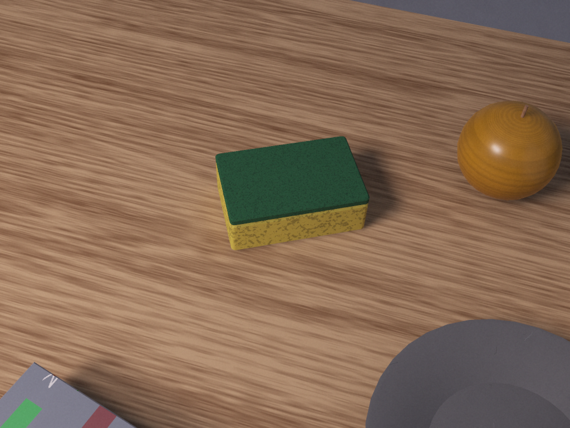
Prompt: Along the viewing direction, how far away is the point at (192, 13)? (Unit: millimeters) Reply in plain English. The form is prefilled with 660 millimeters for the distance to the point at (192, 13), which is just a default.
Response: It's about 663 millimeters away.

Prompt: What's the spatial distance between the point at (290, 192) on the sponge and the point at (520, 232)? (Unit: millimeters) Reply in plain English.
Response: Close to 176 millimeters.

